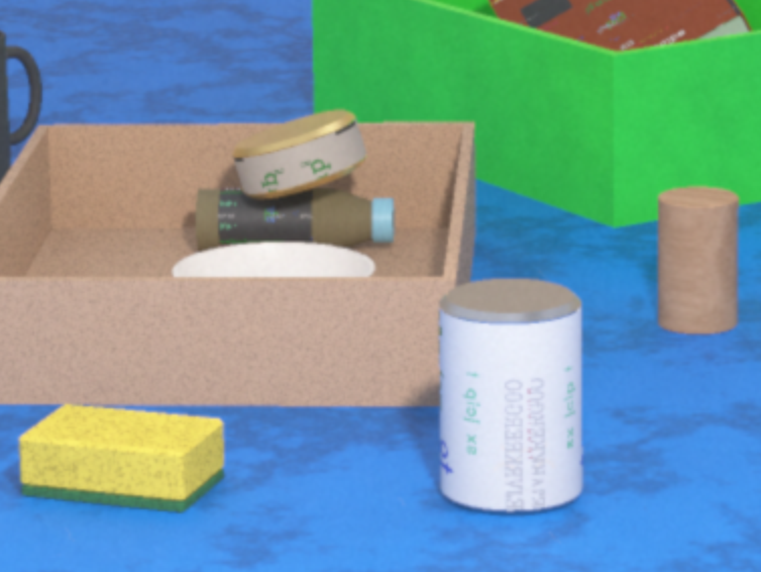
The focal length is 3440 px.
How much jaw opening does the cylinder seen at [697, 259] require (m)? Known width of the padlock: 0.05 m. 0.05
